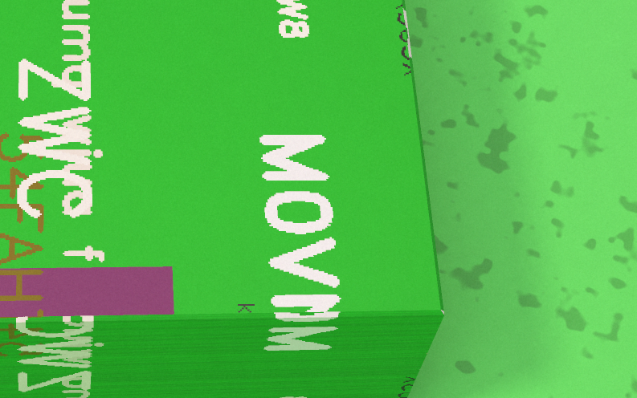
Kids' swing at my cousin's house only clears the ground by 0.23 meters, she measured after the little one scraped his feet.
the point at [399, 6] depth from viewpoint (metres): 0.38
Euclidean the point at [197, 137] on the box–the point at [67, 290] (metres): 0.044
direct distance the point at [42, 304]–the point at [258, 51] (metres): 0.075
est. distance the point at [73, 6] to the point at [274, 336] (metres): 0.084
